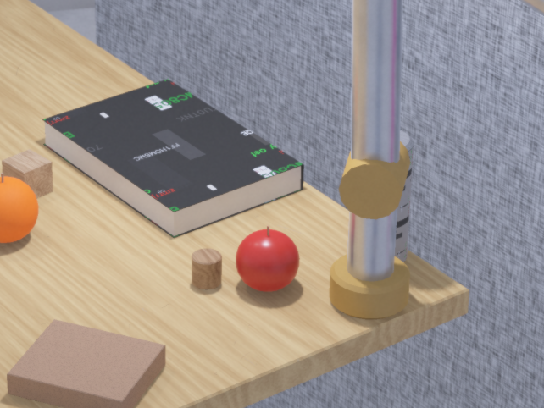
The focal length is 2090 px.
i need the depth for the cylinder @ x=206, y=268 2 m.
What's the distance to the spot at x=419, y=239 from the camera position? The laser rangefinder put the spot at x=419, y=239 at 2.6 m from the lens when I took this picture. 2.6 m.
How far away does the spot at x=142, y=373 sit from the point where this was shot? 1.8 m.
